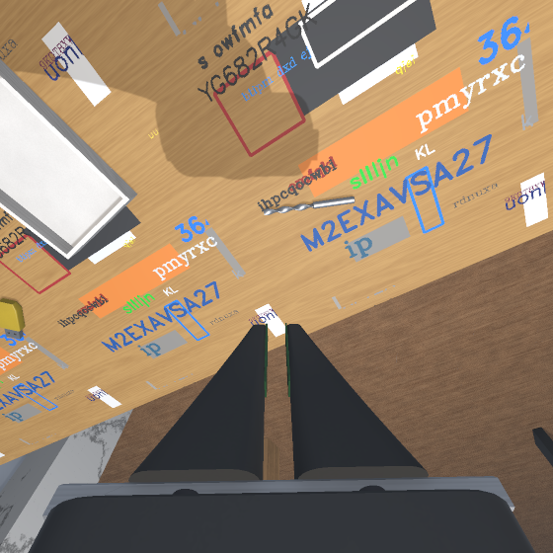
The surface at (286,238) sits 219 mm from the camera.
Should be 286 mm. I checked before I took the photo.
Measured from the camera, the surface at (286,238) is 286 mm away.
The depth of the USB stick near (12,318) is 328 mm.
